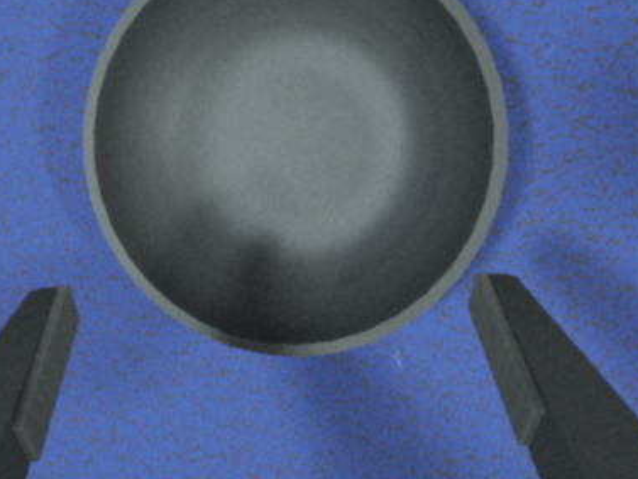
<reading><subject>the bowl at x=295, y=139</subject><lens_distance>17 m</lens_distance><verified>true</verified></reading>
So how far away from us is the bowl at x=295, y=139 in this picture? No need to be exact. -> Roughly 17 centimeters. The 17 m figure must have the wrong number or unit.
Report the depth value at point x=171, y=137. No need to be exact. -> 17 centimeters
